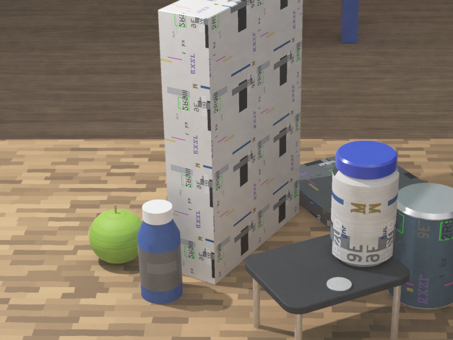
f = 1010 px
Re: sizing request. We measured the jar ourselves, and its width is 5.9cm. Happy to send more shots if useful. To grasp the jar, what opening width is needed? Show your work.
True size ≈ 5.9 cm, as given
So the width is 5.9 cm.
